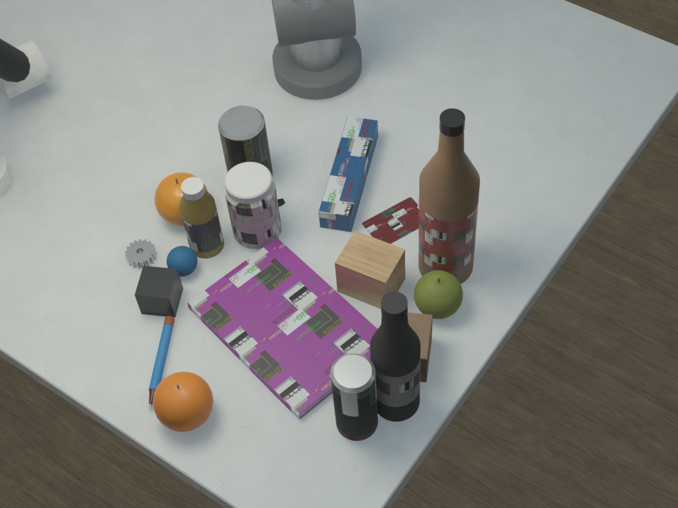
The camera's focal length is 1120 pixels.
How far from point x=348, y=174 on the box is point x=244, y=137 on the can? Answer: 0.16 meters
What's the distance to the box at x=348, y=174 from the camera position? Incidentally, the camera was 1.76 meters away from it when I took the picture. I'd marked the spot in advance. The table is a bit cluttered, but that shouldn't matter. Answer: 1.76 meters
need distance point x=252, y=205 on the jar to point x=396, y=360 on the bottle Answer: 0.36 meters
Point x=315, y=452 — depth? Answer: 1.53 meters
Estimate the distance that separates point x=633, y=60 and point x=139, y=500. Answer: 1.46 meters
